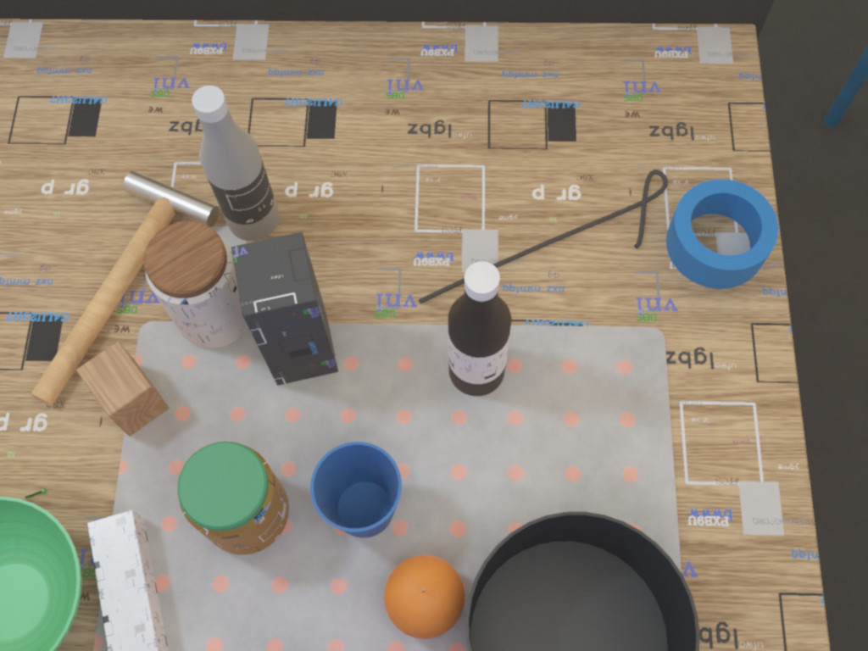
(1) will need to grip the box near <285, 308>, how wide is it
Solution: 7.2 cm.
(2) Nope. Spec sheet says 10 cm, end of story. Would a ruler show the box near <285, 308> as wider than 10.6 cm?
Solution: No.
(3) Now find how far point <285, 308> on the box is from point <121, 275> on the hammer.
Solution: 40.5 cm.
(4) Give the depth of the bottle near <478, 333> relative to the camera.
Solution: 128.3 cm.
